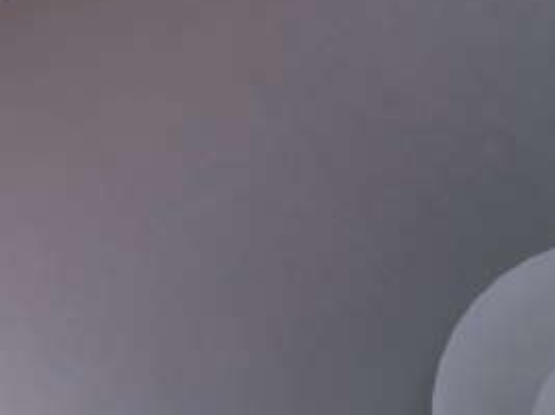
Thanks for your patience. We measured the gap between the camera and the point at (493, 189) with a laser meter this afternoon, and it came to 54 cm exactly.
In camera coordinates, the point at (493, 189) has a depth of 54 cm.
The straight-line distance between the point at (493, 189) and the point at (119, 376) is 19.6 cm.
